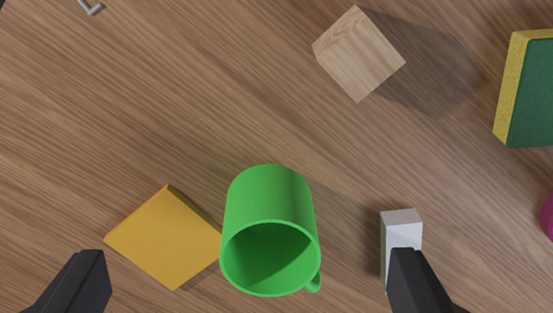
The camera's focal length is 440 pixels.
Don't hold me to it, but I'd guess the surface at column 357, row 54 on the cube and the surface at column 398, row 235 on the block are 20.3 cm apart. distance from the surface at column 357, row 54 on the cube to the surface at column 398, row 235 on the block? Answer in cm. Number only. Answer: 20.7
